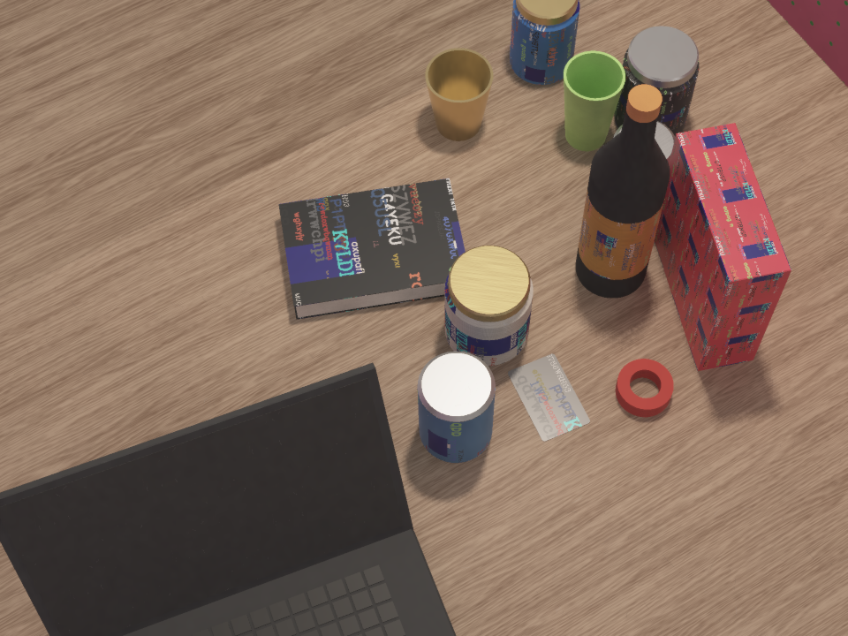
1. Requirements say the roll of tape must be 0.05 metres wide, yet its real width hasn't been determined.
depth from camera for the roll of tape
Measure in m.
1.47 metres
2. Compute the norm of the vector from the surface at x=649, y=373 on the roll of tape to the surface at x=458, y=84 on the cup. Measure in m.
0.4 metres
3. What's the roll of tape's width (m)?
0.06 metres
